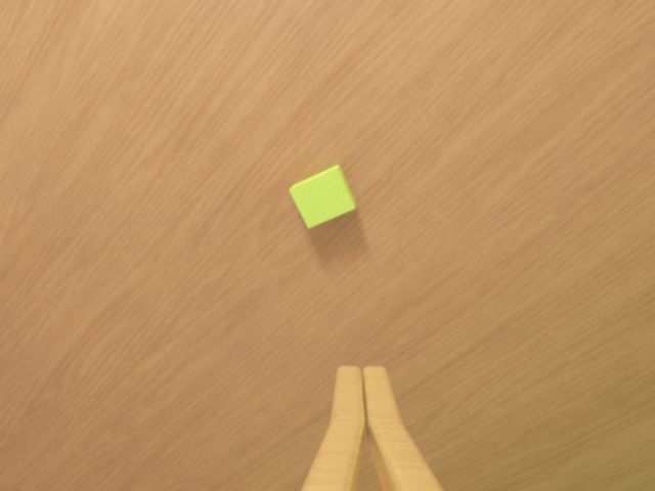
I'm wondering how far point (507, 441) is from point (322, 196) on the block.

26.1 centimetres

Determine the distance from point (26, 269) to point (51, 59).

16.5 centimetres

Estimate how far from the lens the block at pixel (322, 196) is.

23.8 centimetres

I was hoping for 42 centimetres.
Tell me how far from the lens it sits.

23.8 centimetres

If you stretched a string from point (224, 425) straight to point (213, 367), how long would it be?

6.3 centimetres

